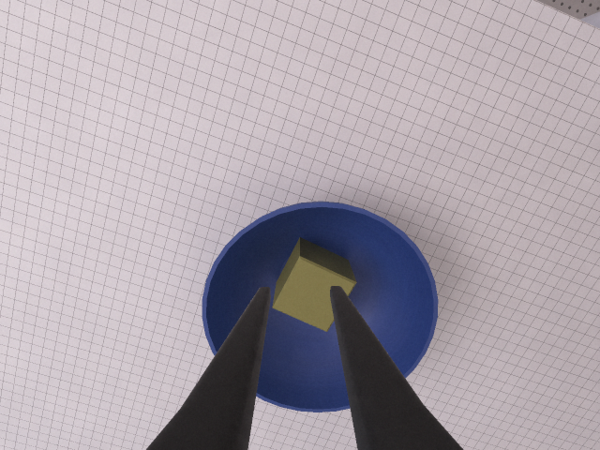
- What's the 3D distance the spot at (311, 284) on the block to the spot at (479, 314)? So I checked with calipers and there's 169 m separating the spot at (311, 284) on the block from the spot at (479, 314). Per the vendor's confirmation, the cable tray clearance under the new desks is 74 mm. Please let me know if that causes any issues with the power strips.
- About 169 mm, going by the photo. Is 169 m a typo?
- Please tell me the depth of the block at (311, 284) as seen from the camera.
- 230 mm.
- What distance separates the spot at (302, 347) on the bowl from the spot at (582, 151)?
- 273 mm.
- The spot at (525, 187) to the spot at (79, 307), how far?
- 391 mm.
